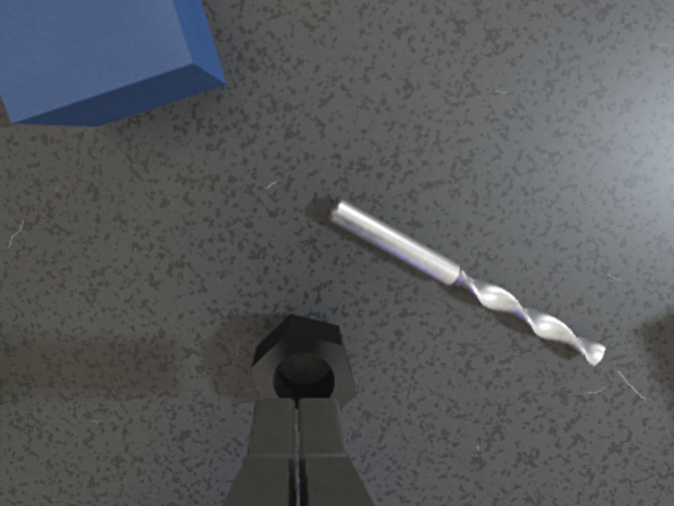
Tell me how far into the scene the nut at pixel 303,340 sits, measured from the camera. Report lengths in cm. 12.8
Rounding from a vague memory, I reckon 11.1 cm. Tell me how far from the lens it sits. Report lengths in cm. 12.8
